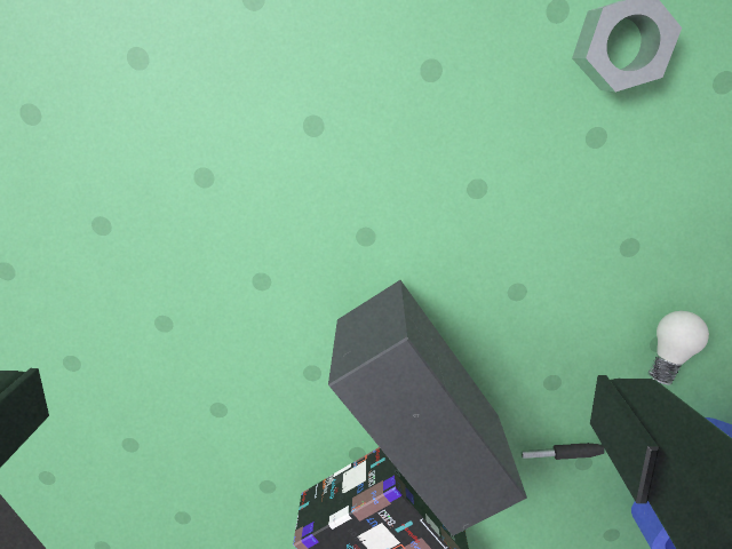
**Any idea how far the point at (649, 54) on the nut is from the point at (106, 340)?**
28 cm

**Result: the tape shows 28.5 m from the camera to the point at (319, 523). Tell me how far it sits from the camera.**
Roughly 28.5 cm. The 28.5 m figure must have the wrong number or unit.

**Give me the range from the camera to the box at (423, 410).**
22.7 cm

